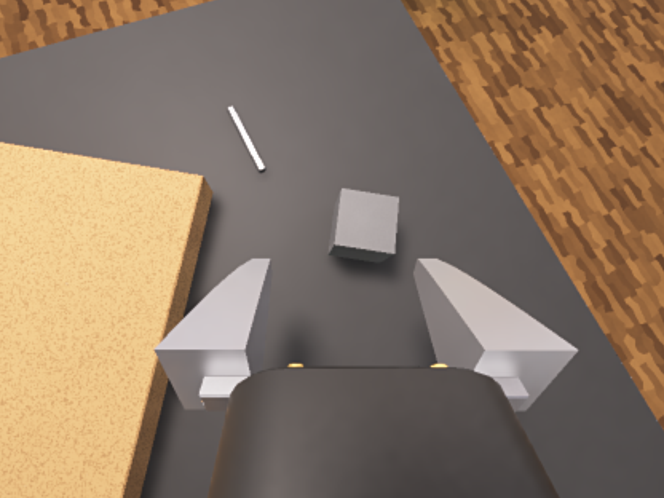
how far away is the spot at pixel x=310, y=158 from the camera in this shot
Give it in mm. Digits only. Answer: 198
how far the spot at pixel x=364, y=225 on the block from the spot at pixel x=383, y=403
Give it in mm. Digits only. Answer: 110
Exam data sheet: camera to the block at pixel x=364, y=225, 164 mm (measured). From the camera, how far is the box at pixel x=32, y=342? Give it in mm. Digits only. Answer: 130
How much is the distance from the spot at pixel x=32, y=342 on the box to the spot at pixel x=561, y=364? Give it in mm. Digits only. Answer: 206
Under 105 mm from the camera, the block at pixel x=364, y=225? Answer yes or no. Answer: No.
